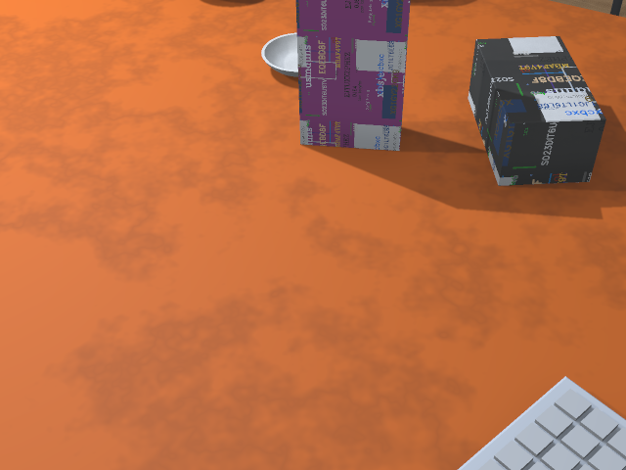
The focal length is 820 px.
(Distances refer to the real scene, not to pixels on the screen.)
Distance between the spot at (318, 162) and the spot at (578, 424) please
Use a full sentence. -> A string stretched from the spot at (318, 162) to the spot at (578, 424) would measure 32.4cm.
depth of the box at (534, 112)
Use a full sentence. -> Seen from the camera, the box at (534, 112) lies at a depth of 65.4cm.
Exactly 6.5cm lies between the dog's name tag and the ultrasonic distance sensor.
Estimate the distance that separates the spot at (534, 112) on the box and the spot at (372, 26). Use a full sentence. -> The vector from the spot at (534, 112) on the box to the spot at (372, 26) has a length of 14.7cm.
